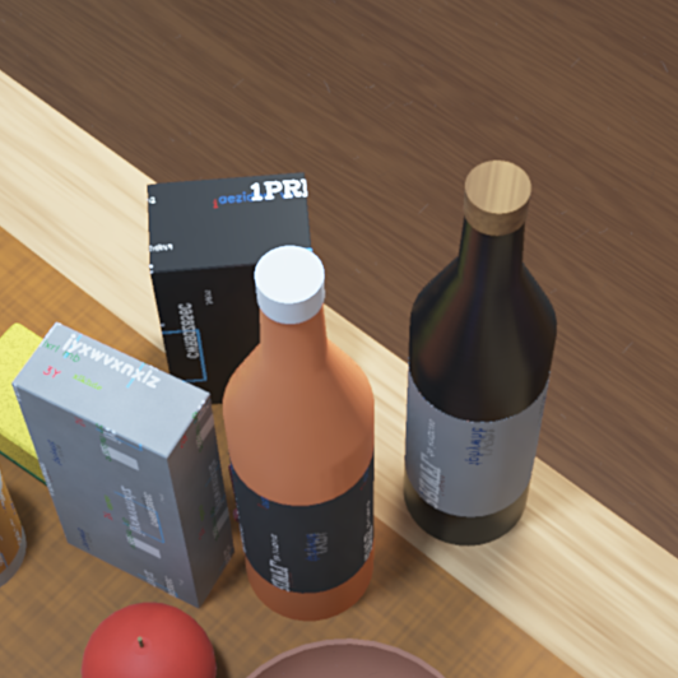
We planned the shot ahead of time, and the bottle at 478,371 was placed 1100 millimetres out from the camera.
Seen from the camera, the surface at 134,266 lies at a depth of 1458 millimetres.
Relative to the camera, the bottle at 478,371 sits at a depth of 1100 millimetres.
